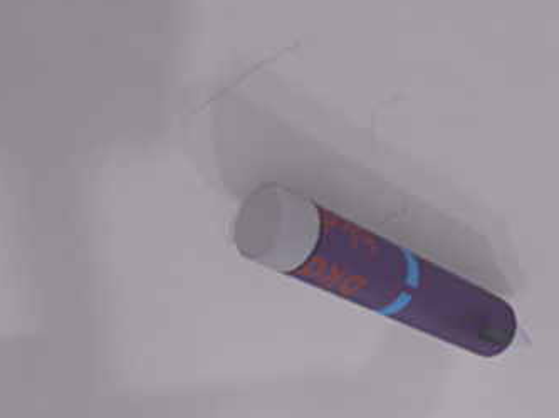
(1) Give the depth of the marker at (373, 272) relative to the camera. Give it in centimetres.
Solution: 16.2 centimetres
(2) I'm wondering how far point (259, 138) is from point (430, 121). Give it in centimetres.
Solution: 3.5 centimetres
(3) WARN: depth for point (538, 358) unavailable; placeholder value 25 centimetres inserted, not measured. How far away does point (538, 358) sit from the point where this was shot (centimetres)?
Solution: 23.5 centimetres
